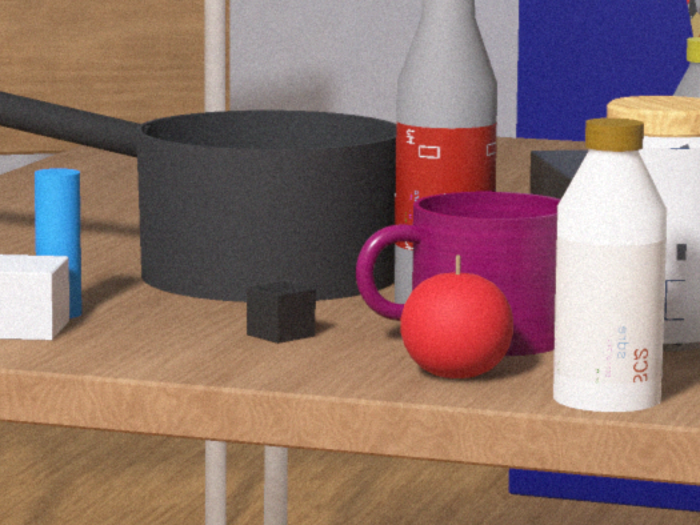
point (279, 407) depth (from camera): 1.38 m.
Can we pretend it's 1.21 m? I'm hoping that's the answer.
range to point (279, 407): 1.38 m.
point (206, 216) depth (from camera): 1.6 m.
